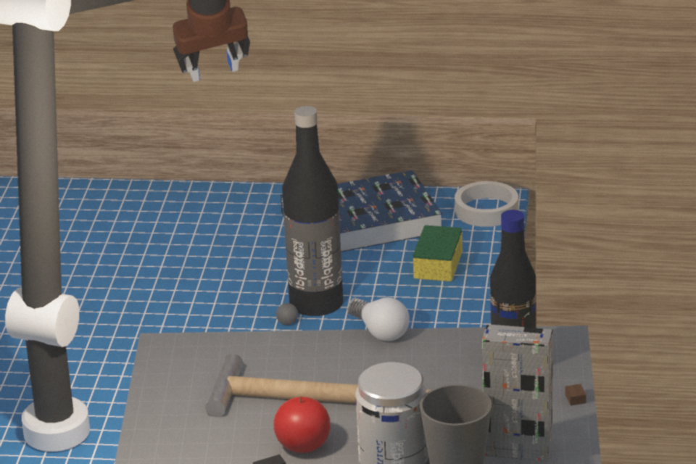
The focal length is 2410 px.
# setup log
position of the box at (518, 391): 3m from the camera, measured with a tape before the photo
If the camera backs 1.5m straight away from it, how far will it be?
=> 4.5m
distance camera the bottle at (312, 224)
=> About 3.29m
